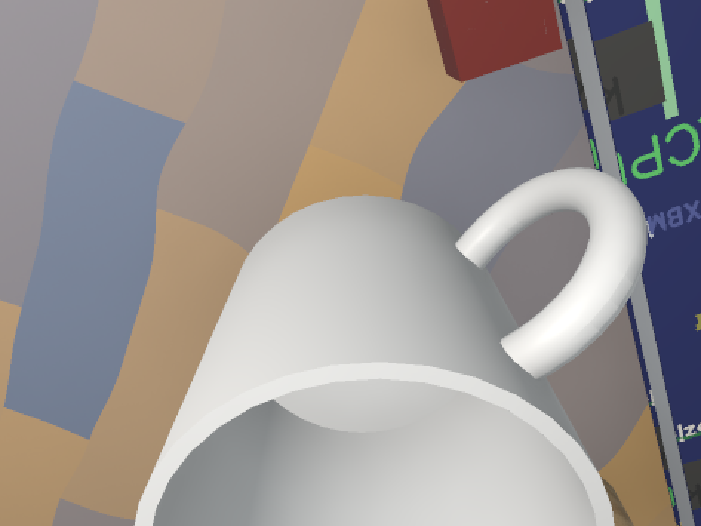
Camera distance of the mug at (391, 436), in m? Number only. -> 0.204
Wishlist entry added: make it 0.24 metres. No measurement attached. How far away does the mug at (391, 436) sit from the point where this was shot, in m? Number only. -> 0.204
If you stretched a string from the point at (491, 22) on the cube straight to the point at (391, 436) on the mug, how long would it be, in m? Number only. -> 0.132
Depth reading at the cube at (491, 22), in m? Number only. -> 0.141
